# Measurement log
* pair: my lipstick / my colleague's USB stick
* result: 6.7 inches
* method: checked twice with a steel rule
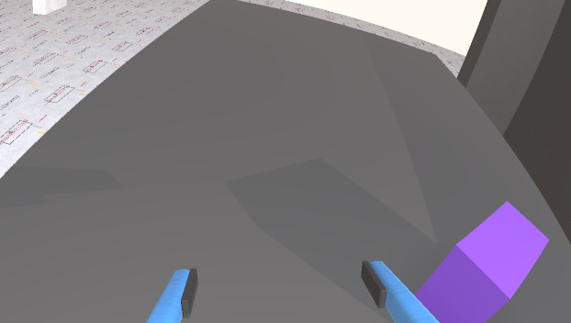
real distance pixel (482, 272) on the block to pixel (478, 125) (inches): 16.2
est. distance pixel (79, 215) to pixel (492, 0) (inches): 89
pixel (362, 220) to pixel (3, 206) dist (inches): 10.3
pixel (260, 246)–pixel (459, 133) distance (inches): 13.9
